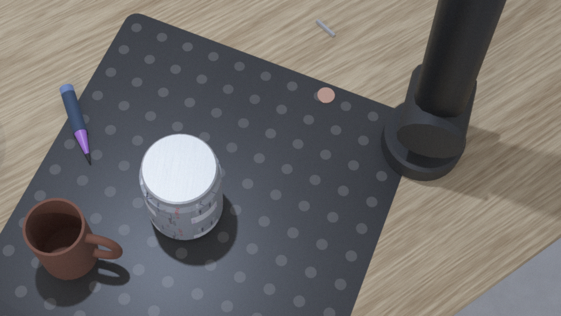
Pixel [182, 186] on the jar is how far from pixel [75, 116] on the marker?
roughly 21.7 cm
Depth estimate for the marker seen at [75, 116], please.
roughly 98.2 cm
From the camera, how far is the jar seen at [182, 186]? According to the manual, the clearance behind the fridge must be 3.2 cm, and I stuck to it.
roughly 84.6 cm
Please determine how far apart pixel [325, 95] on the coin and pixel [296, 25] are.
roughly 11.3 cm
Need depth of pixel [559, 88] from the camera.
roughly 105.2 cm
